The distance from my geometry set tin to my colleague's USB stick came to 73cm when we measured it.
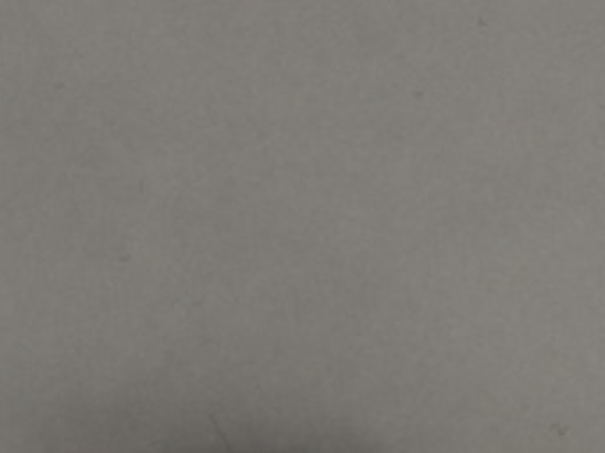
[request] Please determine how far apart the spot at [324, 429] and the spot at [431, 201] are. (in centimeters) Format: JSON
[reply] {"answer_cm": 4.5}
